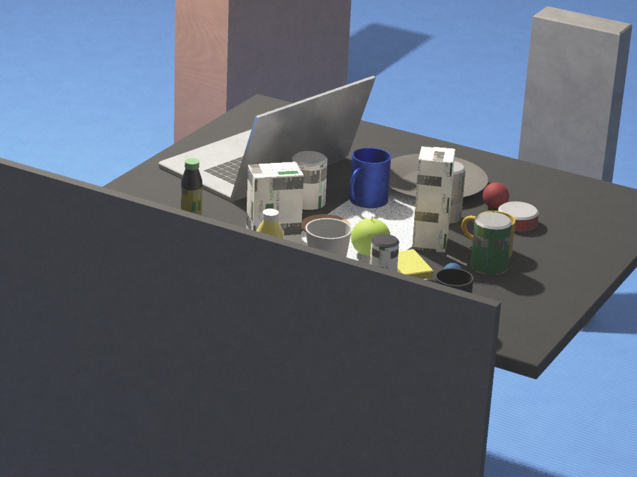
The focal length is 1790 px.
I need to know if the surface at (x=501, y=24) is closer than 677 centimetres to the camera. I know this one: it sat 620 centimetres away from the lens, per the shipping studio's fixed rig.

Yes

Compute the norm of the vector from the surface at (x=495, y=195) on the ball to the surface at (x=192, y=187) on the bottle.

55 centimetres

